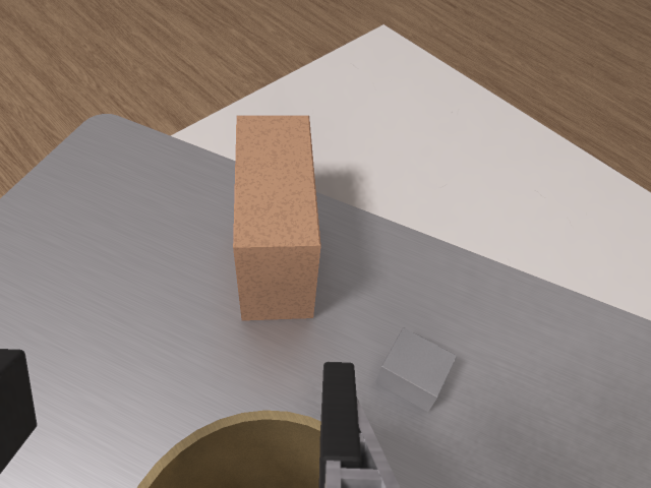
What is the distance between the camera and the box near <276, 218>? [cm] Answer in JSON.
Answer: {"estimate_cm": 26.3}
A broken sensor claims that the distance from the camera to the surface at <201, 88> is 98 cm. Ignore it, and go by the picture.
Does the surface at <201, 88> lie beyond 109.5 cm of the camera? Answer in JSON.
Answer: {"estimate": true}
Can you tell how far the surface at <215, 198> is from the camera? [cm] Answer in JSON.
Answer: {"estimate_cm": 36.1}
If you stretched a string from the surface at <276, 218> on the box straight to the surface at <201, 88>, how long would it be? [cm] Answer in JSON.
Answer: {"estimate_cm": 147.2}
